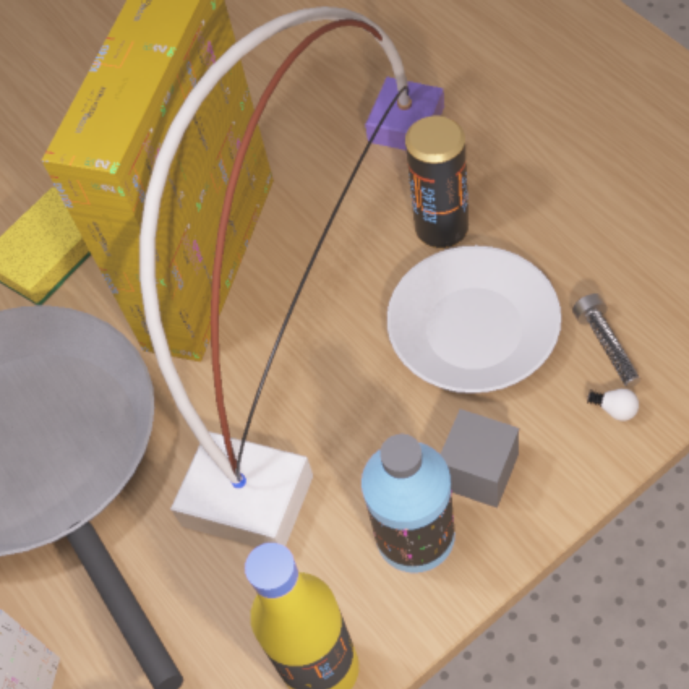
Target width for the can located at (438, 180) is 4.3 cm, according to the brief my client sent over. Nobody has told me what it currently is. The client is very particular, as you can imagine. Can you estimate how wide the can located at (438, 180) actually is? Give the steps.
Distance ≈ 101.4 cm
Edge pixels: (410, 184), (465, 180)
Apparent span = √((465 - 410)² + (184 - 180)²) = 55 px
Focal length ≈ 1130 px
Real span = distance · apparent span / focal length = 101.4 · 55 / 1130 = 4.9 cm
